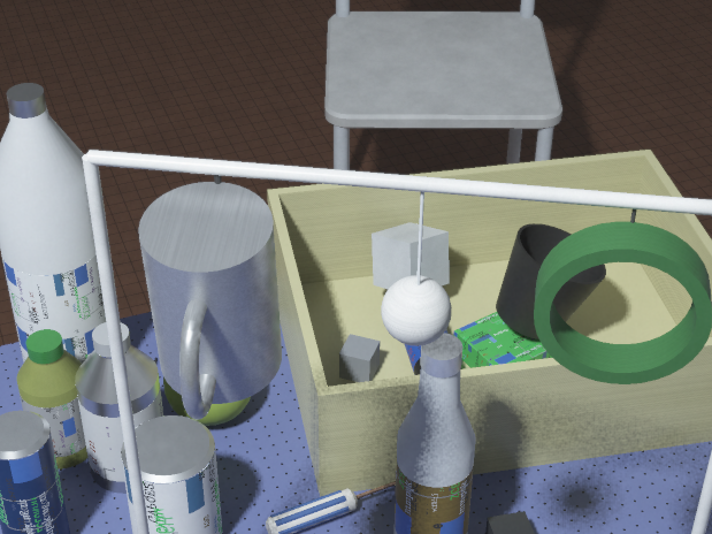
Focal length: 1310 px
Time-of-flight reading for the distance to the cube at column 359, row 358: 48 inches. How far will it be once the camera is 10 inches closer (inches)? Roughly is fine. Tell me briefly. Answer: That comes to 38 inches.
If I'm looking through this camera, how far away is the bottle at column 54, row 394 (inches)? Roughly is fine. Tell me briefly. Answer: Depth: 43 inches.
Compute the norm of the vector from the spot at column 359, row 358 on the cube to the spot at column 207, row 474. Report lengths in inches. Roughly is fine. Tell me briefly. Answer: I get 10 inches.
